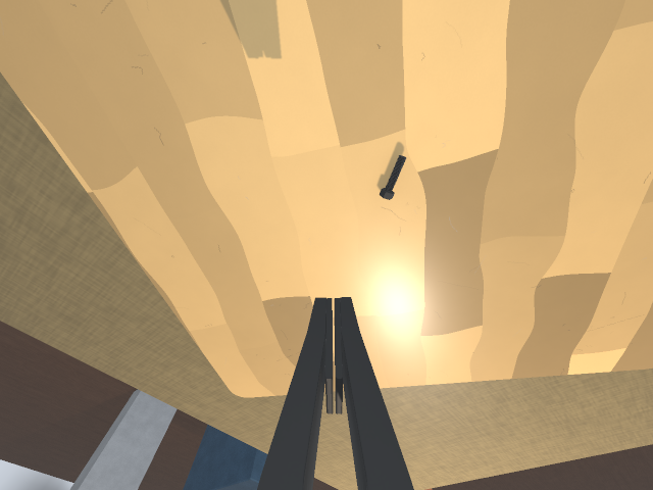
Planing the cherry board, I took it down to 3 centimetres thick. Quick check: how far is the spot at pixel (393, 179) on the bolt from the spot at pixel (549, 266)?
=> 14 centimetres.
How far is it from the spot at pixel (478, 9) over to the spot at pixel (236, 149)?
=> 13.9 centimetres.
